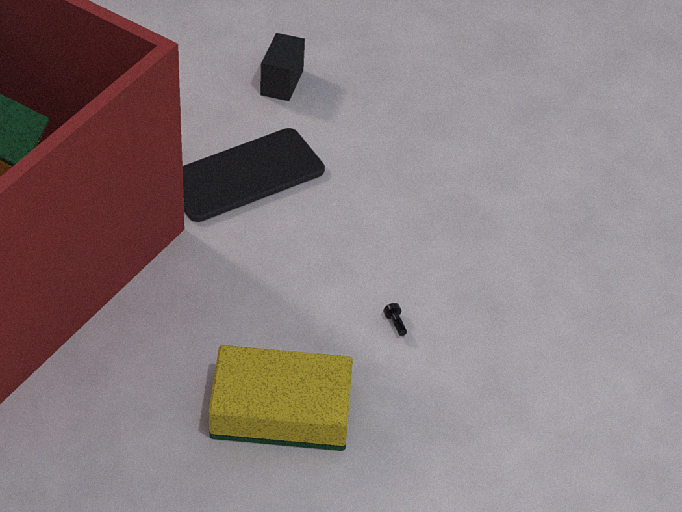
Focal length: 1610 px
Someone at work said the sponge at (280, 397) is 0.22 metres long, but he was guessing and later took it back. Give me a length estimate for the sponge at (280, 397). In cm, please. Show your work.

Distance from the camera ≈ 129.9 cm
Opposite edges: (212, 391), (349, 403)
Size in the image = √((349 - 212)² + (403 - 391)²) = 138 px
Physical size = distance from the camera × size in the image / focal length = 129.9 × 138 / 1610 = 11.1 cm
